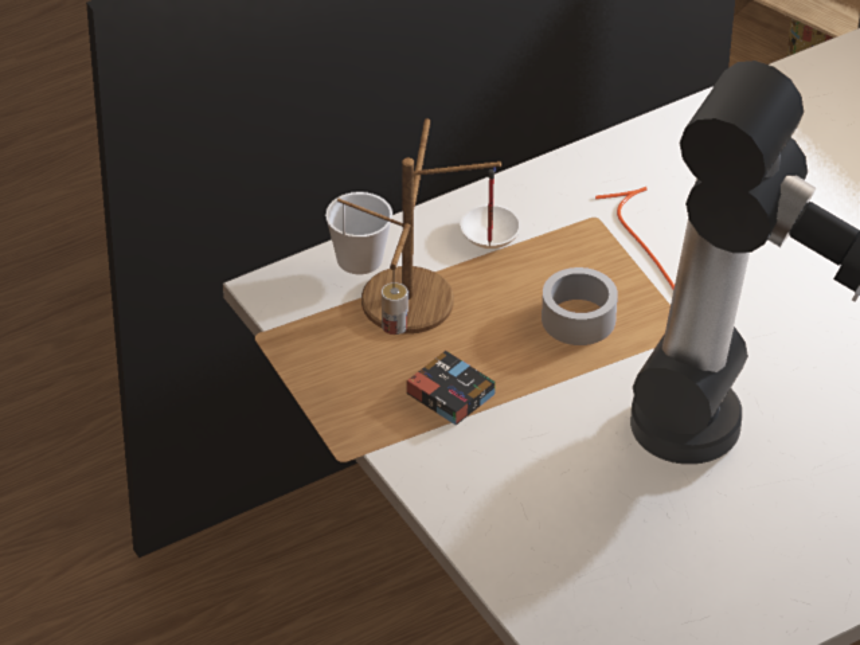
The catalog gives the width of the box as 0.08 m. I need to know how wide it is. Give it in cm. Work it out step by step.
Physical span ~ 8.0 cm (as stated)
Answer: 8.0 cm
